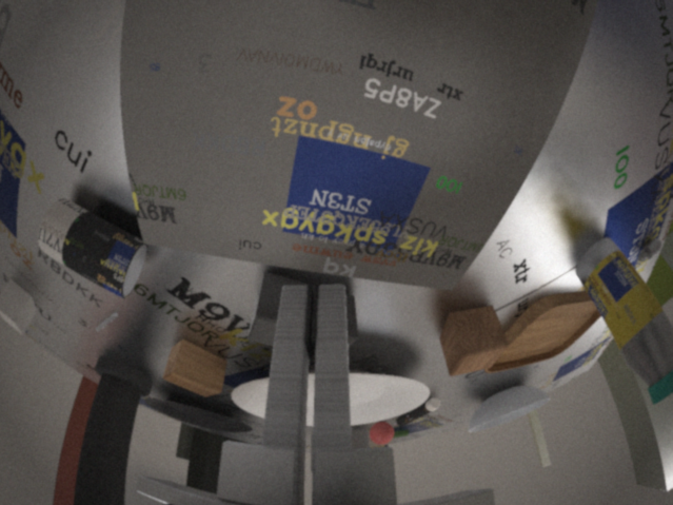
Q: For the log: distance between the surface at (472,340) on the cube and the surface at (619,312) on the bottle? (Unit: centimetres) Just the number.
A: 11.3
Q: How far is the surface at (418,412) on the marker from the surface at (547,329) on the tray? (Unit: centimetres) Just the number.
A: 21.9
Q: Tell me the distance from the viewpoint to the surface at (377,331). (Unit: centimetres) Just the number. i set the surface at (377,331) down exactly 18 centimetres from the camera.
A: 18
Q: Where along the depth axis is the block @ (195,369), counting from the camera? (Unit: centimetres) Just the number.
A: 18
